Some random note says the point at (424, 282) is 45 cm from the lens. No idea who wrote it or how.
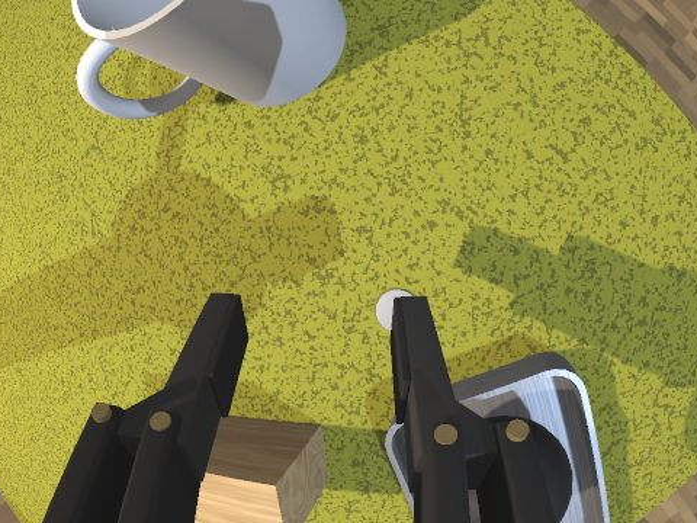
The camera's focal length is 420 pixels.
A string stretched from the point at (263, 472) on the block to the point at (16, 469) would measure 42 cm.
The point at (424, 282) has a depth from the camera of 20 cm.
